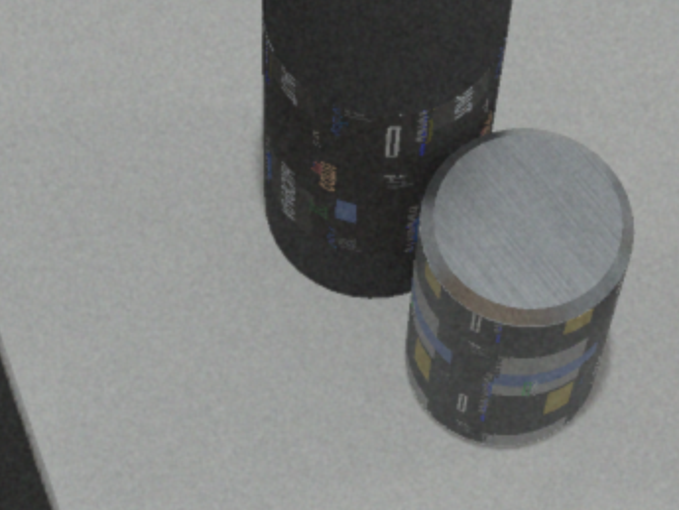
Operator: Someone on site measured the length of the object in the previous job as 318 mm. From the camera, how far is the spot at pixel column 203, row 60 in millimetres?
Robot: 1045 mm
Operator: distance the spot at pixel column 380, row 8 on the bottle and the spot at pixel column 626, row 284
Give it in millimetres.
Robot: 224 mm
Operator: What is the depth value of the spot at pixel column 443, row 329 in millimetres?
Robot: 915 mm
